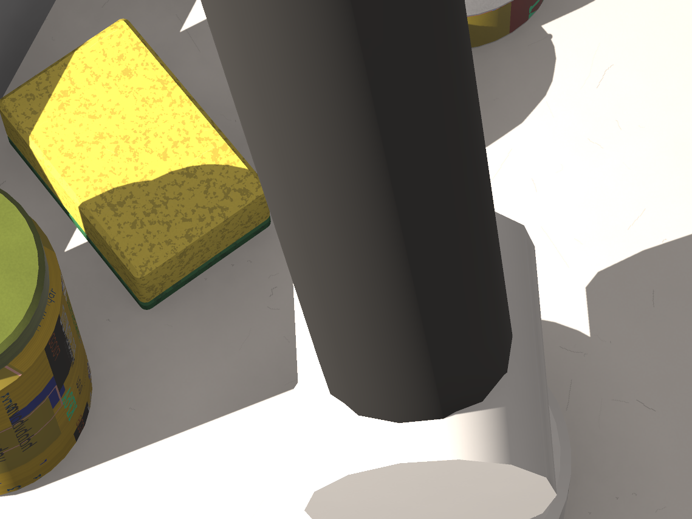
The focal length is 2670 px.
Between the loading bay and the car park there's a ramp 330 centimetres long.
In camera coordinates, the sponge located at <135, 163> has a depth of 98.8 centimetres.
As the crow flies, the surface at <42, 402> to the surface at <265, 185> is 24.7 centimetres.
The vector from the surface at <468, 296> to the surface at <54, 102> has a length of 29.2 centimetres.
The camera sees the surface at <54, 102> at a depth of 99.9 centimetres.
